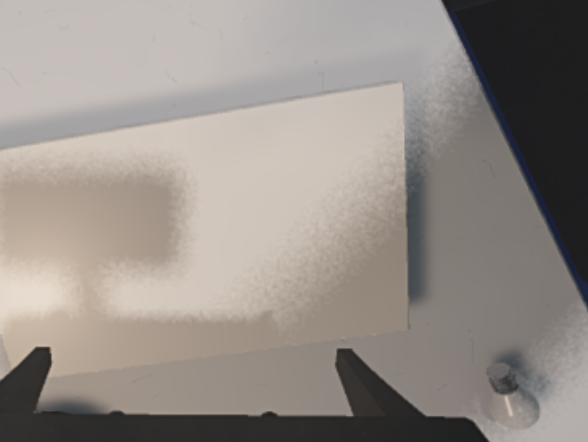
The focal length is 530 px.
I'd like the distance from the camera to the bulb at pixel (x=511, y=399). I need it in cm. 33.4
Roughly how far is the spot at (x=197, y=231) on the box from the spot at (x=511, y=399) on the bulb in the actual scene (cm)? 21.2
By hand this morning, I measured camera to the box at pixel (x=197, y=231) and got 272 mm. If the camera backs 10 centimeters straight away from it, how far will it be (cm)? 37.2
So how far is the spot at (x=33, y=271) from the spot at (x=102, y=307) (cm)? 4.2
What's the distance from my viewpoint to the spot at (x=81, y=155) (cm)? 25.2
